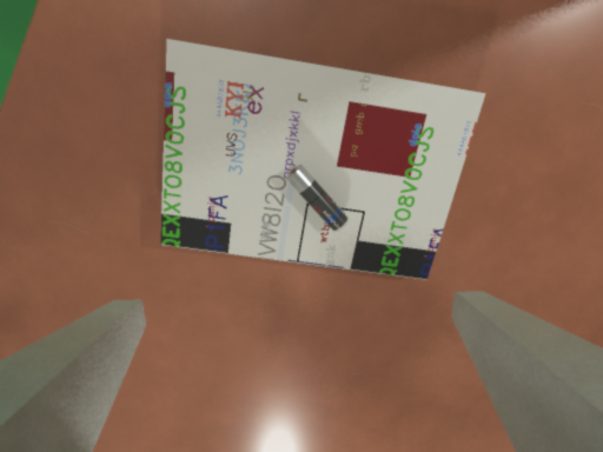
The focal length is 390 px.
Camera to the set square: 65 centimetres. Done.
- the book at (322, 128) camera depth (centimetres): 26
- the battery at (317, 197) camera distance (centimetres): 26.3
